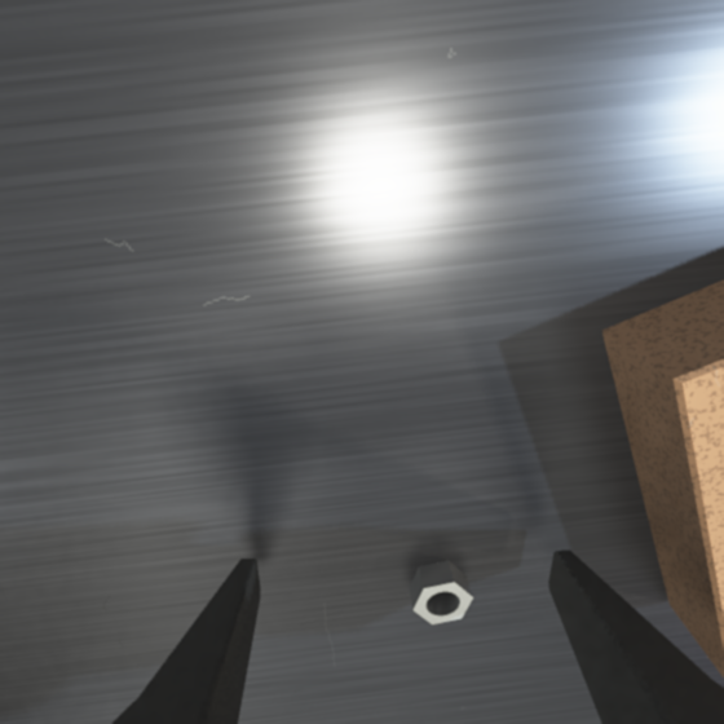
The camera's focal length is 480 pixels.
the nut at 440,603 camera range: 12 cm.
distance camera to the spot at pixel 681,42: 7.6 cm.
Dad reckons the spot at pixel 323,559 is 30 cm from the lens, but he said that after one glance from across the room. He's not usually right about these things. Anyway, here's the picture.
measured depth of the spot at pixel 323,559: 11.6 cm.
